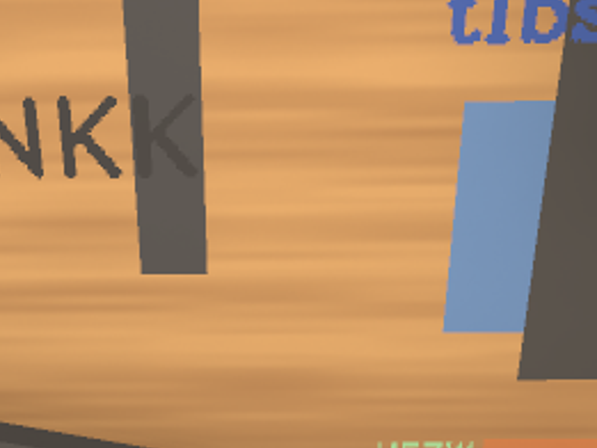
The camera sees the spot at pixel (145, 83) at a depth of 12 centimeters.
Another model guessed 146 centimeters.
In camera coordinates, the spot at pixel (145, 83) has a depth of 12 centimeters.
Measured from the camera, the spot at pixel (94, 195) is 13 centimeters away.
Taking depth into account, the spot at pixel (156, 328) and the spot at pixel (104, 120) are 4 centimeters apart.
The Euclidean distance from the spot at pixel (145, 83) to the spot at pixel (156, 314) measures 4 centimeters.
